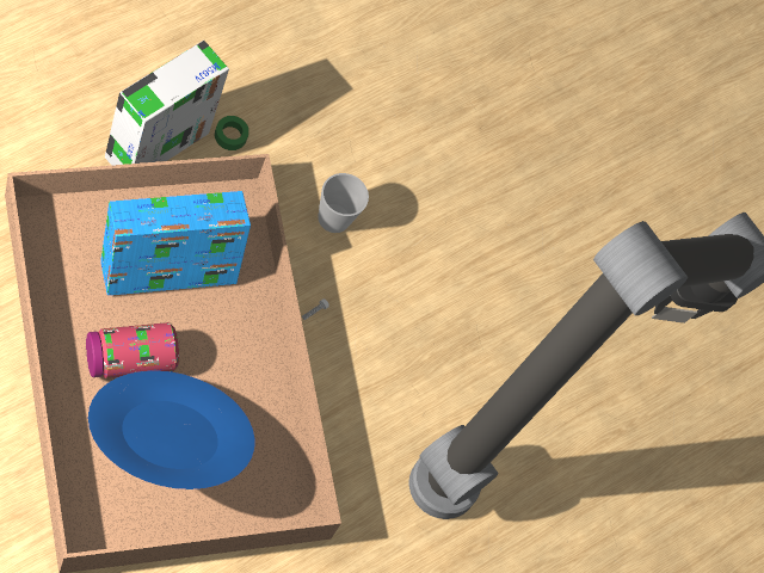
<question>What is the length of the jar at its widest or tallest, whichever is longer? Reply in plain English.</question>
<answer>I'd say 0.13 m.</answer>
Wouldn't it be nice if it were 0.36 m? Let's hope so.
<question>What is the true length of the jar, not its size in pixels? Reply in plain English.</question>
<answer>Somewhere around 0.13 m.</answer>
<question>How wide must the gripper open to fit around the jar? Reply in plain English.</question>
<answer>It measures about 0.07 m.</answer>
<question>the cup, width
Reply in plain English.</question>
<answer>Maybe 0.09 m.</answer>
